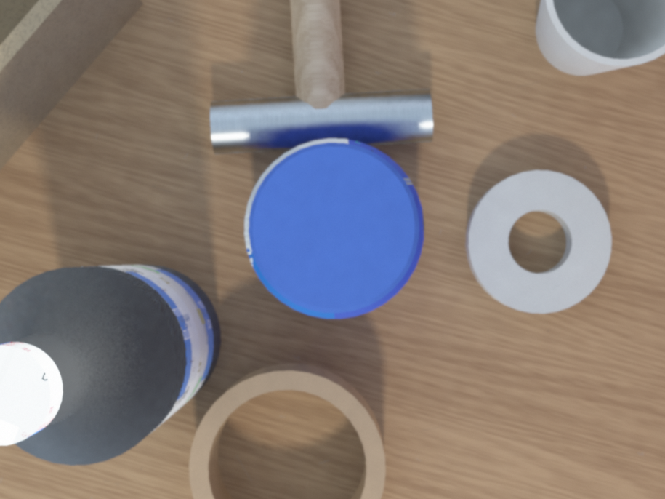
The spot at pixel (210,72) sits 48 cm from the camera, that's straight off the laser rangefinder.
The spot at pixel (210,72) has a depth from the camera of 48 cm.
